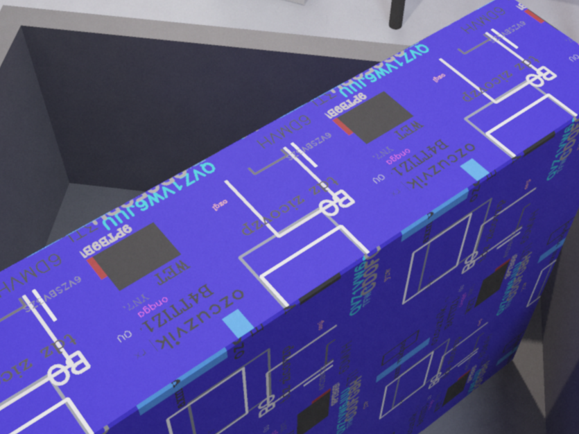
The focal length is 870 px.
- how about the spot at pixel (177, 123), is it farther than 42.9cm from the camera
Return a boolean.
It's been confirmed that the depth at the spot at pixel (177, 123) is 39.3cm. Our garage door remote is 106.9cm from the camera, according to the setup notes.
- False.
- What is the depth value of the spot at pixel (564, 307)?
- 35.1cm.
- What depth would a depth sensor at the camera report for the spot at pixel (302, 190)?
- 22.1cm.
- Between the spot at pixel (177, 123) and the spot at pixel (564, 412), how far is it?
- 20.5cm.
